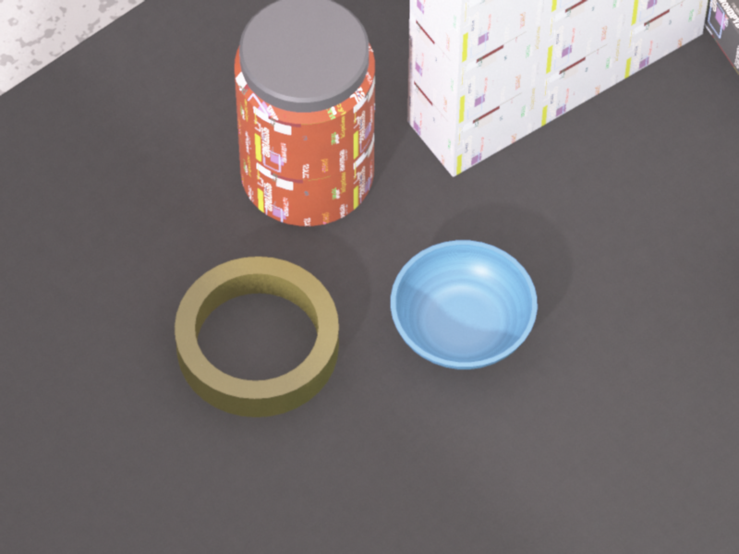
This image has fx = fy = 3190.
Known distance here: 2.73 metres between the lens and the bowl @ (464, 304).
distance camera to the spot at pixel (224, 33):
2.88 metres
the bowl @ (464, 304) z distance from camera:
2.73 metres
